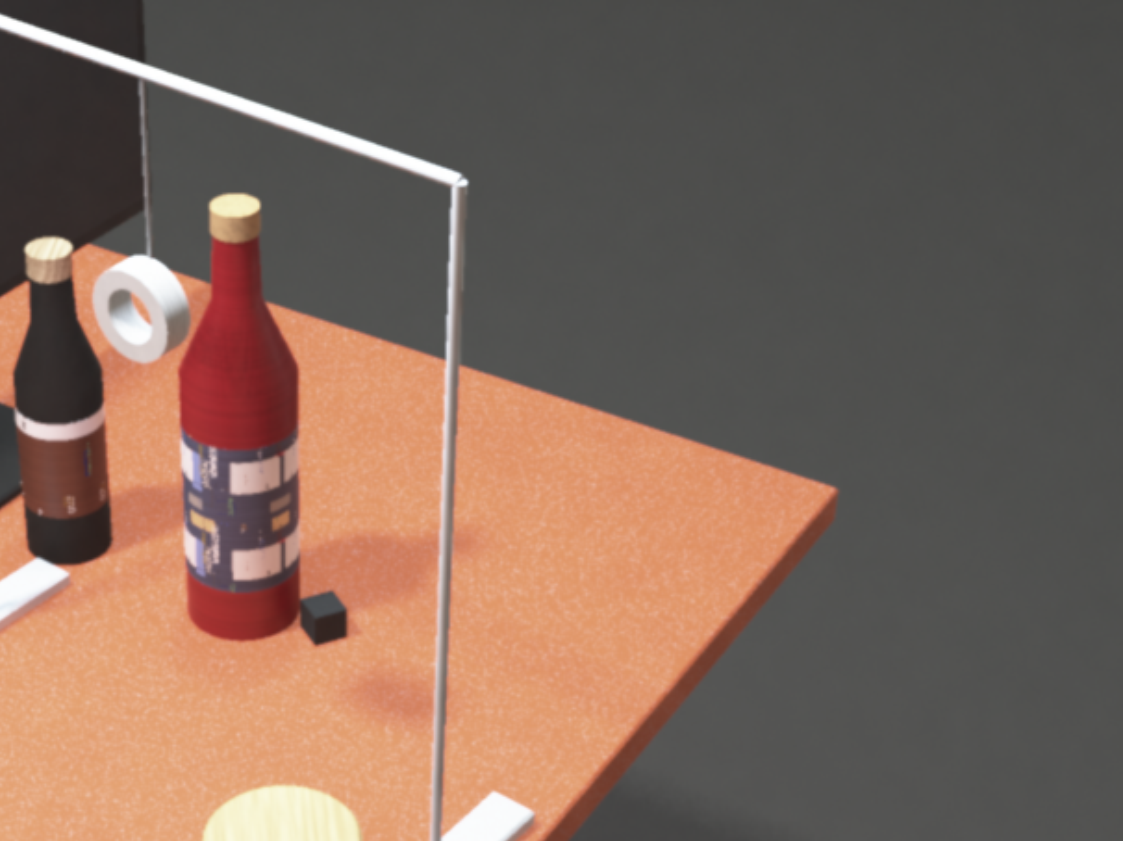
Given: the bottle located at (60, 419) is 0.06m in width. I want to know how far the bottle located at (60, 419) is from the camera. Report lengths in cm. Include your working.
Real span = 6.0 cm (your figure)
Edge pixels: (16, 404), (103, 399)
Span in the image = √((103 − 16)² + (404 − 399)²) = 87 px
Focal length ≈ 2330 px
Depth = focal length × real span / span in the image = 2330 × 6.0 / 87 = 160.7 cm
